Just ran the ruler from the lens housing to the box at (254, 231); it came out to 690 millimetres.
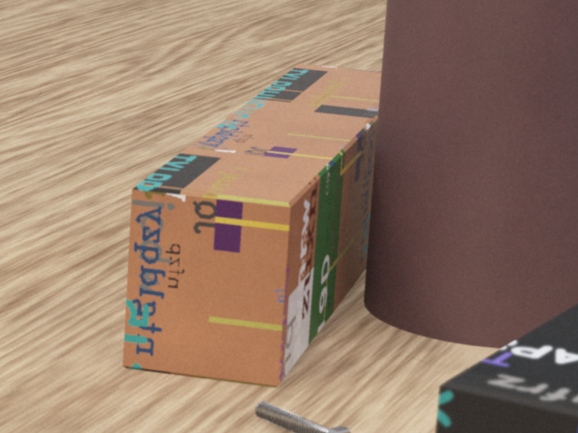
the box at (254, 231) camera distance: 690 millimetres
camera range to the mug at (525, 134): 740 millimetres
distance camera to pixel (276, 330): 695 millimetres
